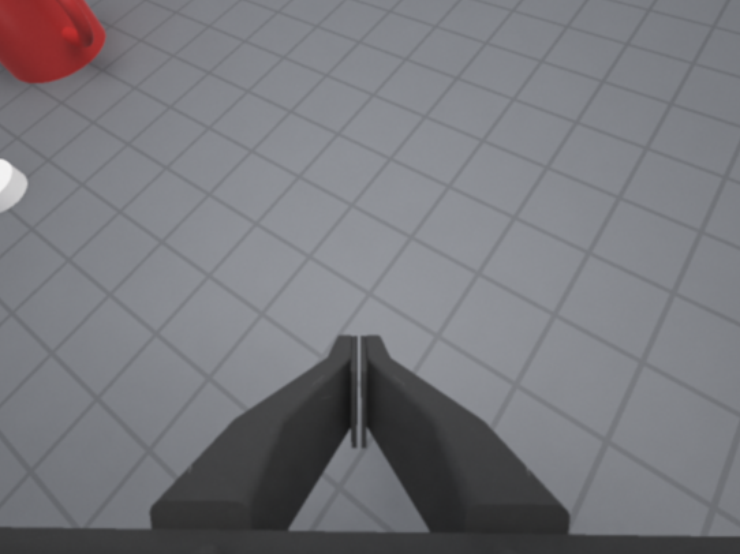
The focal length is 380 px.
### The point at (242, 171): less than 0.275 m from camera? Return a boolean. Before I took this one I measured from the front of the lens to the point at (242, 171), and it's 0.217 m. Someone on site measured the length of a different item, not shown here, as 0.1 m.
True.

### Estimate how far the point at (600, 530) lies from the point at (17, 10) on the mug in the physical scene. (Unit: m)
0.4 m.

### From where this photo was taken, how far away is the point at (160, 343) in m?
0.175 m.

